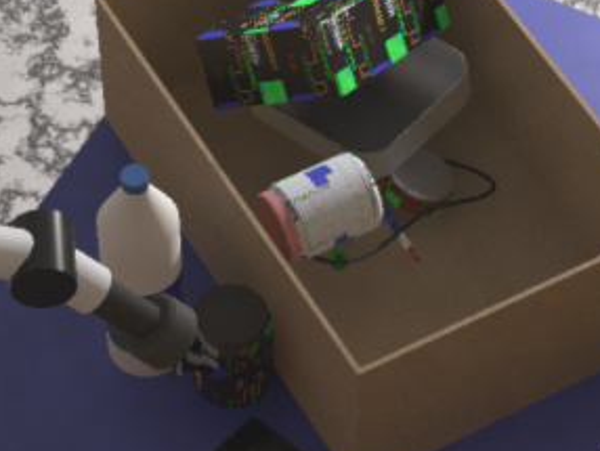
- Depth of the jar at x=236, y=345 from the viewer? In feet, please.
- Close to 11 feet.
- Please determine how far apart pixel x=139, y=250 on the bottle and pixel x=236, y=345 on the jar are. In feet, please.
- Close to 0.5 feet.
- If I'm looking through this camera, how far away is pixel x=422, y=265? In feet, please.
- 11.7 feet.
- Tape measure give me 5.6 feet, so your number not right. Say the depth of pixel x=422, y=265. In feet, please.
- 5.6 feet, going by the figure you gave.
